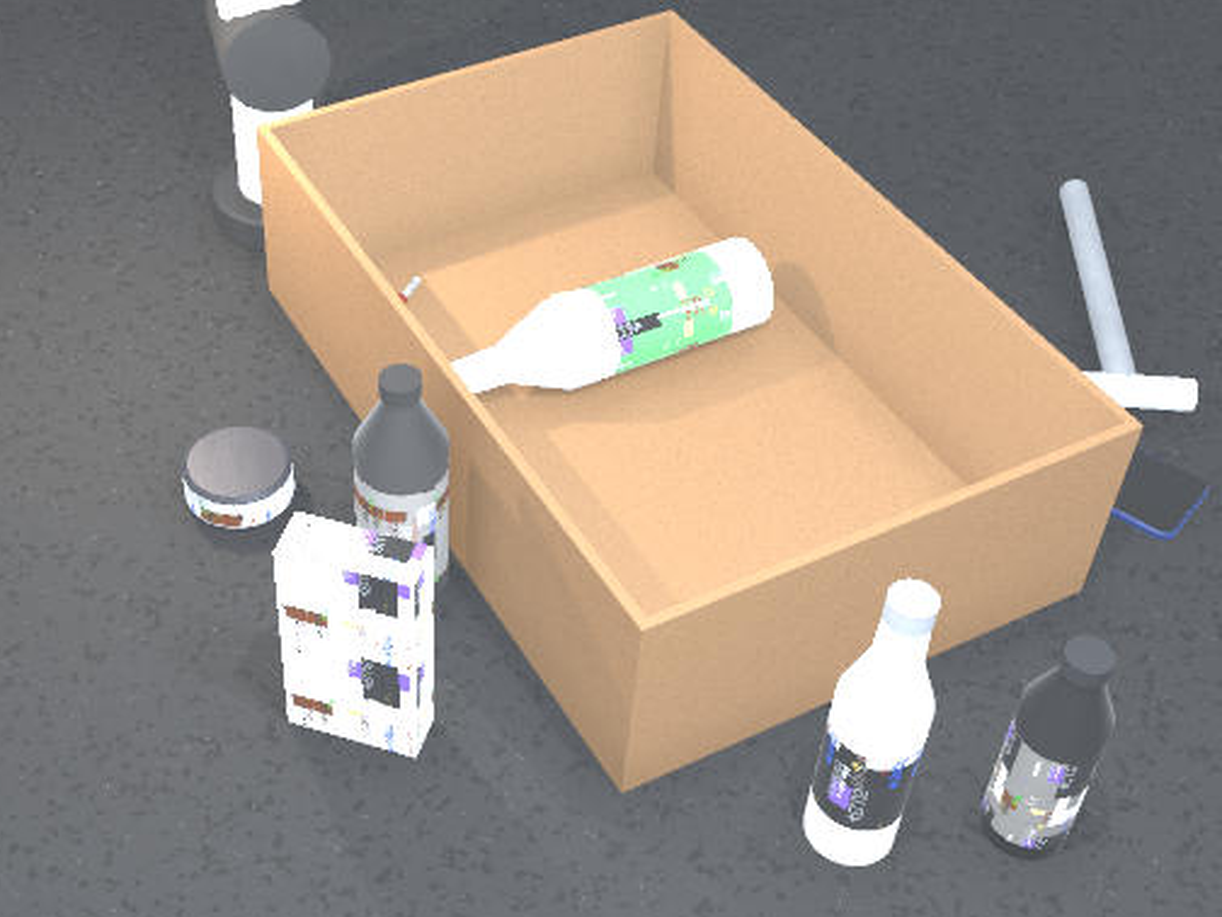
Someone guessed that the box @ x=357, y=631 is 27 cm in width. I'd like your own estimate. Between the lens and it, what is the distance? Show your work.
Actual span ~ 10.1 cm
Edges: (282, 635), (432, 635)
Apparent span = 432 - 282 = 150 px
Focal length ~ 1820 px
Depth = focal length * actual span / apparent span = 1820 * 10.1 / 150 = 122.5 cm
